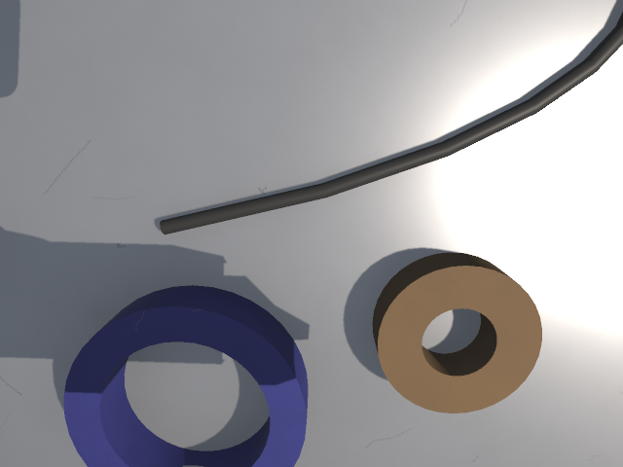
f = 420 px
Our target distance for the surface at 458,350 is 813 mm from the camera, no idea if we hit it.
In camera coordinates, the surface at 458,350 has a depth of 203 mm.
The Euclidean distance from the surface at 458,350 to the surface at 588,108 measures 120 mm.
